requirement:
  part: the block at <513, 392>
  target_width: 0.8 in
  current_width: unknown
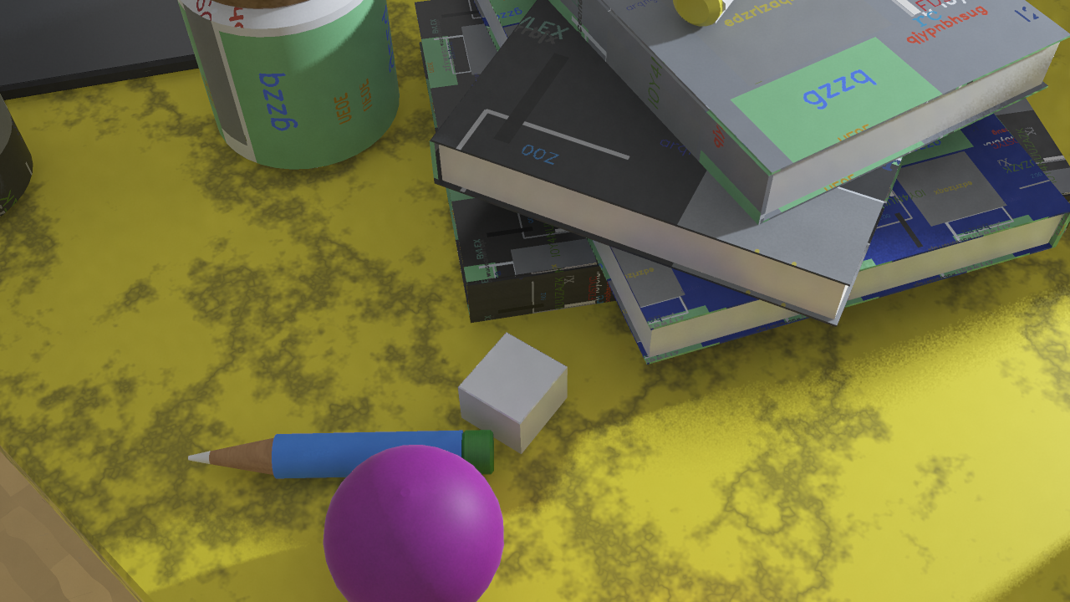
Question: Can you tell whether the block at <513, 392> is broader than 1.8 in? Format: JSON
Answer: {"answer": false}

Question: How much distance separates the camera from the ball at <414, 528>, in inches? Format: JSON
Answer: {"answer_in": 13.2}

